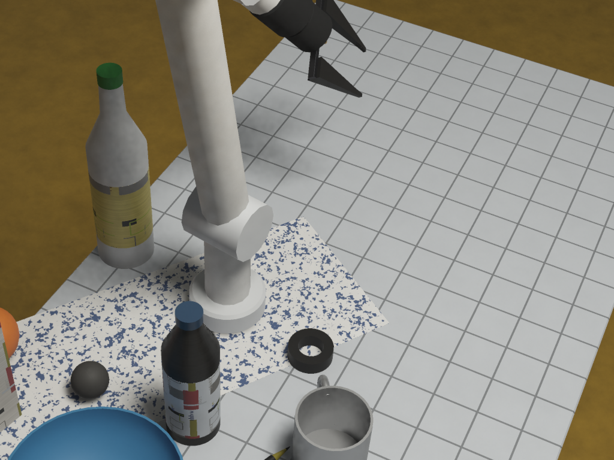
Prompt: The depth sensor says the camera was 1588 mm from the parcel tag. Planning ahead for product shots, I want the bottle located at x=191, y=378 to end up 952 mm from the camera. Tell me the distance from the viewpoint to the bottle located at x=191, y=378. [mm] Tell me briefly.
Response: Roughly 1137 mm from the viewpoint.

